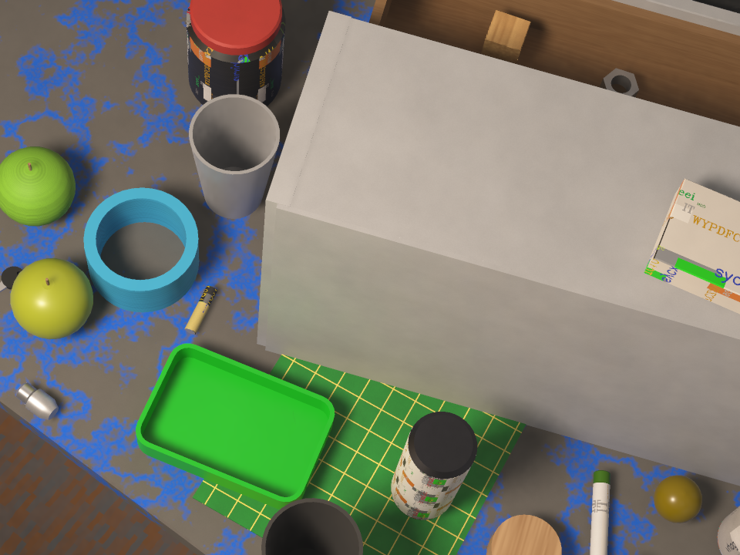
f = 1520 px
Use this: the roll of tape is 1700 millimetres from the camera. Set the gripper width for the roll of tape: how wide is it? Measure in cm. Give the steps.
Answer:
Depth: about 170.0 cm (given)
Endpoints: (85, 254), (198, 245)
Apparent size = sqrt((198 - 85)^2 + (254 - 245)^2) = 113 px
Actual size = depth * apparent size / focal length = 170.0 * 113 / 1520 = 12.6 cm
